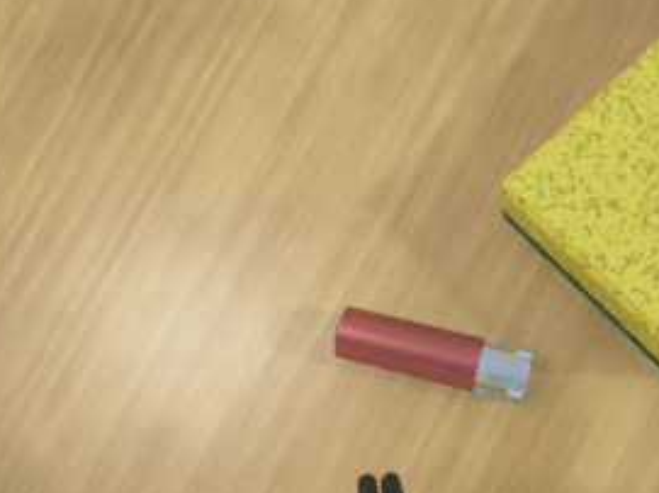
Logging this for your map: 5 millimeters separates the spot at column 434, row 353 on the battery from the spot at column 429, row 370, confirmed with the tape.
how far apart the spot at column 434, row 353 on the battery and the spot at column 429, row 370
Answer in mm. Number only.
5
